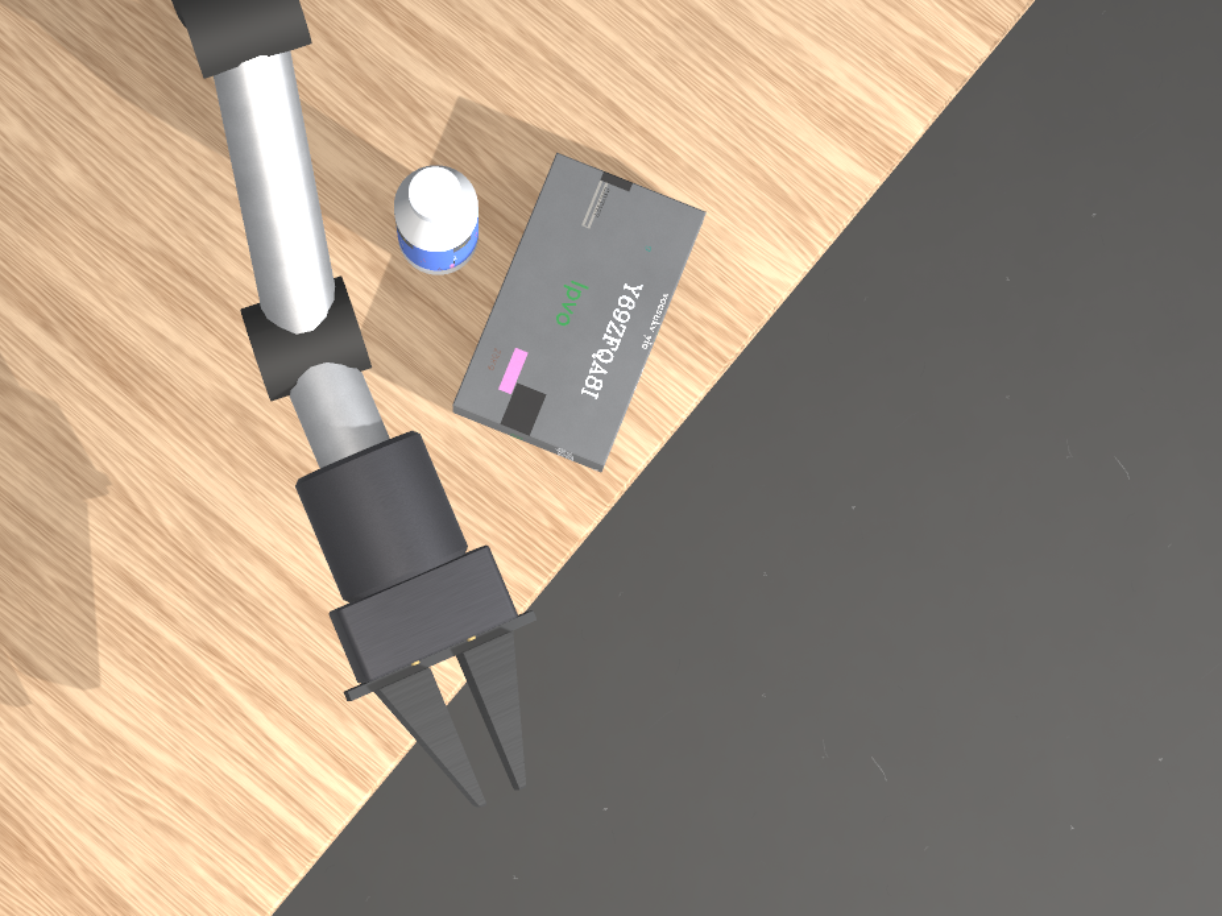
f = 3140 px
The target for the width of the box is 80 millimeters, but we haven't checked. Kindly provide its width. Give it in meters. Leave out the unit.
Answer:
0.1
